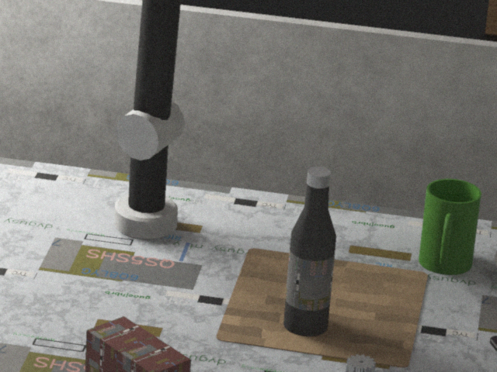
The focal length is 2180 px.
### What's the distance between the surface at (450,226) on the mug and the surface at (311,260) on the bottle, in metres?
Approximately 0.3 m

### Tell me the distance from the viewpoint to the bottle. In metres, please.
Approximately 2.8 m

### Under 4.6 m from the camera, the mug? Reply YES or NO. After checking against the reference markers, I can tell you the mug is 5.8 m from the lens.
NO

